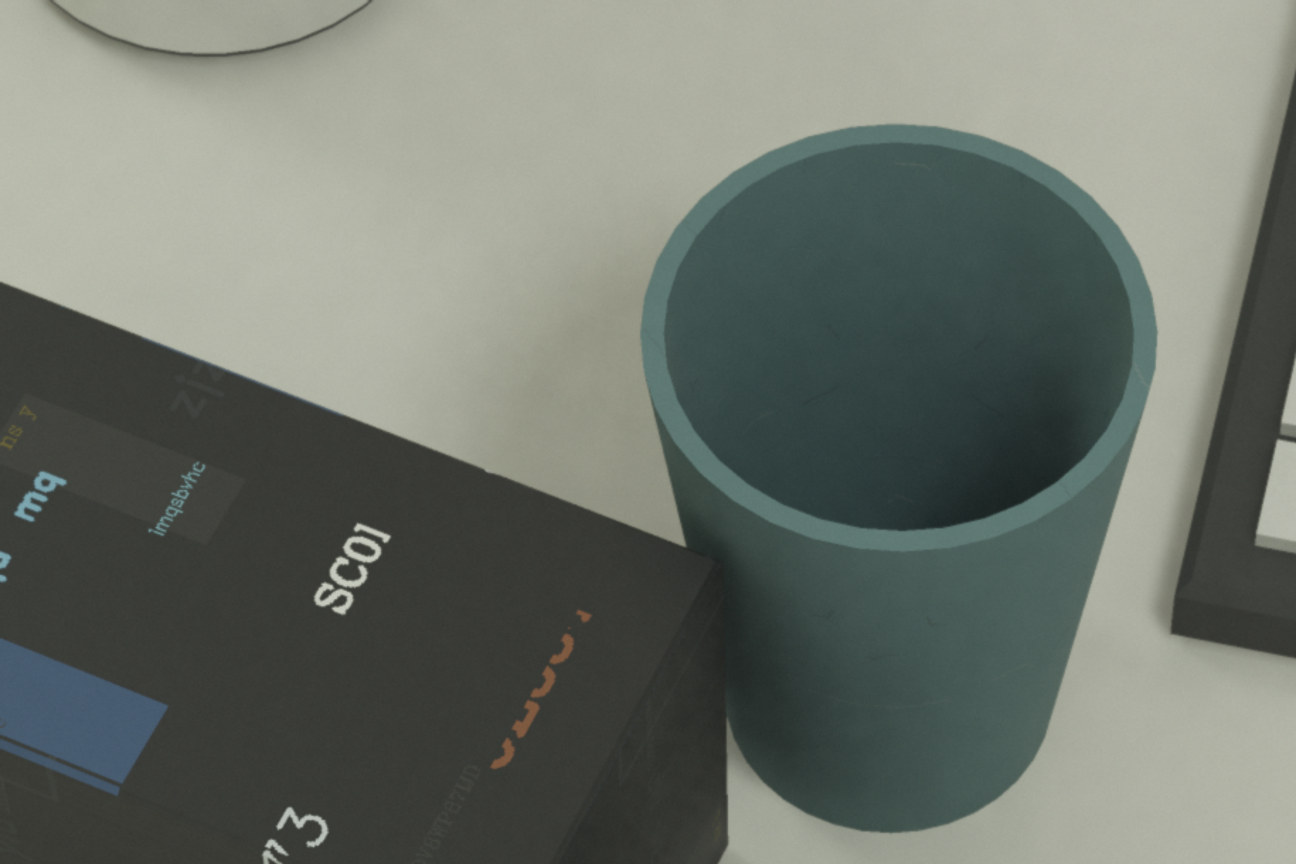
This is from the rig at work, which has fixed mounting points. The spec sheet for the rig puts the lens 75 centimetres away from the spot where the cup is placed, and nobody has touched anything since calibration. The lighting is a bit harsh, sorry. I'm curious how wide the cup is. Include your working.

Distance from the camera = 75.0 cm (given)
Opposite edges: (652, 403), (1104, 539)
Size in the image = √((1104 − 652)² + (539 − 403)²) = 472 px
Focal length ≈ 5890 px
Actual size = distance from the camera × size in the image / focal length = 75.0 × 472 / 5890 = 6.0 cm
